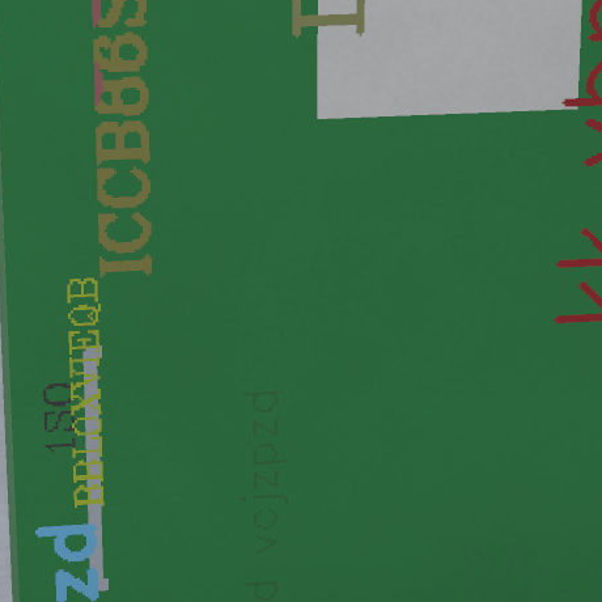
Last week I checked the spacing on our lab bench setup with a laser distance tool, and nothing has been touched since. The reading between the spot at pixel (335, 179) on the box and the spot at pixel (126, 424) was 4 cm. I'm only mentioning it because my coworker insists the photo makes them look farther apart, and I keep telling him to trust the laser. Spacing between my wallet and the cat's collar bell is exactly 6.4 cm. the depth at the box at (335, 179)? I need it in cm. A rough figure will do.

26 cm from the camera.

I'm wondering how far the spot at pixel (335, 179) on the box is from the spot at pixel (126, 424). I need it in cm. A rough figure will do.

That's given as 4 cm.

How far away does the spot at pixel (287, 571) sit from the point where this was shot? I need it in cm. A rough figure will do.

That's 27 cm.

